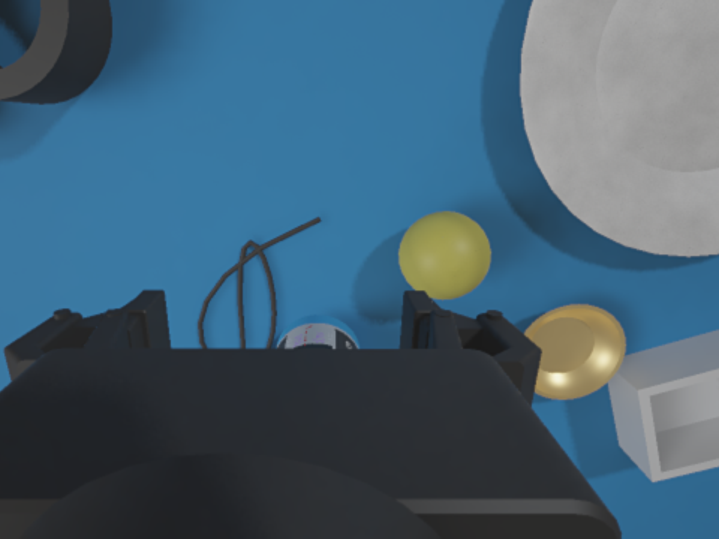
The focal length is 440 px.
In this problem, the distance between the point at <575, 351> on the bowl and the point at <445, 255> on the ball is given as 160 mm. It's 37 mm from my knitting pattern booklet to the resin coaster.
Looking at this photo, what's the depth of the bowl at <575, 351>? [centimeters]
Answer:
35.5
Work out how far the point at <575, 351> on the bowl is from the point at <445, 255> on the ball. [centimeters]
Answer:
16
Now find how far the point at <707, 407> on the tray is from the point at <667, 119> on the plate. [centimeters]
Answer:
23.5
